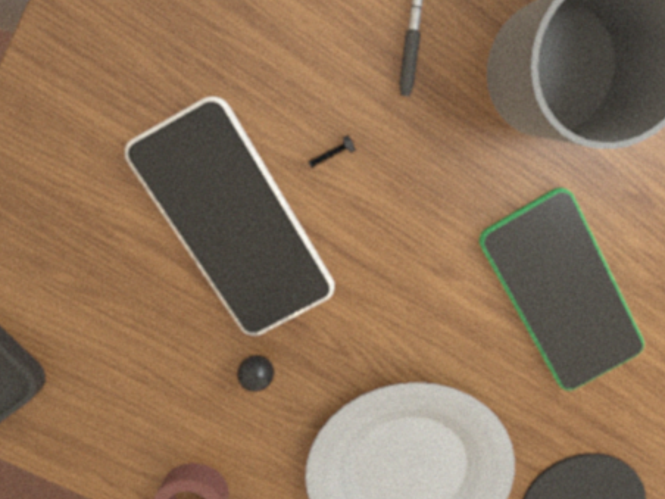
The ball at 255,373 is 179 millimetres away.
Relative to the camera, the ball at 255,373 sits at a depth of 179 millimetres.
